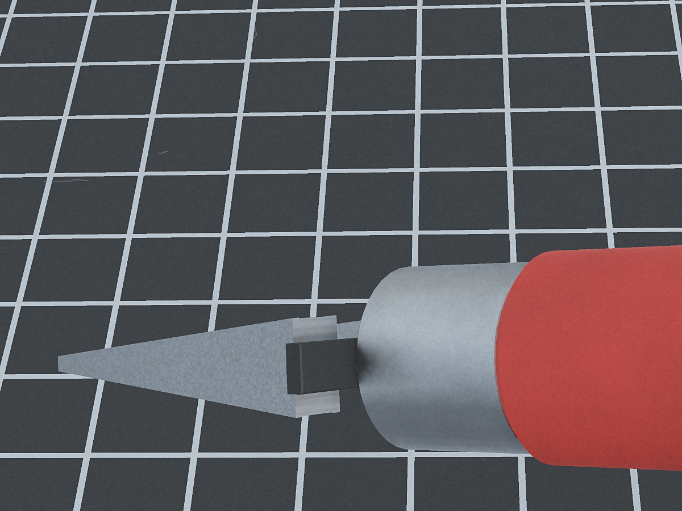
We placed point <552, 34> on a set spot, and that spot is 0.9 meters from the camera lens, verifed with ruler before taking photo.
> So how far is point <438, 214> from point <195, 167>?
0.121 meters
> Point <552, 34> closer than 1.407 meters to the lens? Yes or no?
Yes
